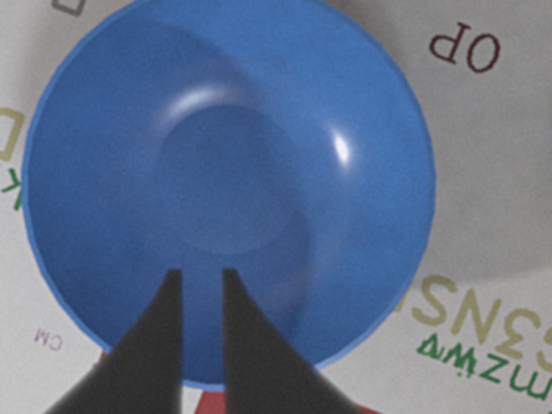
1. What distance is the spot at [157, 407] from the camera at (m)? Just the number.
0.079
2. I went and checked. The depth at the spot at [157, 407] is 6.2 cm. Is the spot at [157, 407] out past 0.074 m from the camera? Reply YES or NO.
NO
